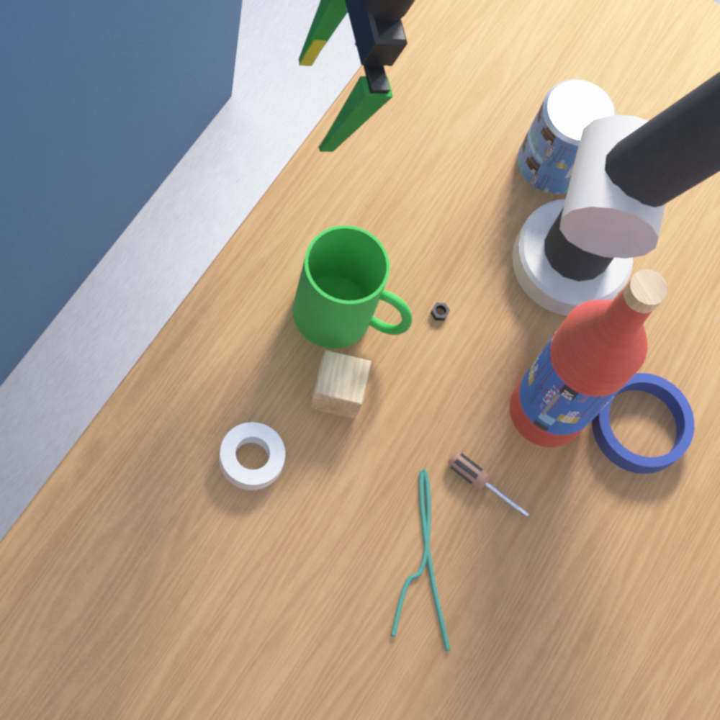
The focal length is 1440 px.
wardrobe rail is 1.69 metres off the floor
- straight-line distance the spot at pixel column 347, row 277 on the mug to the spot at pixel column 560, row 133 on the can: 0.25 metres
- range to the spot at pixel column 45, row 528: 1.29 metres
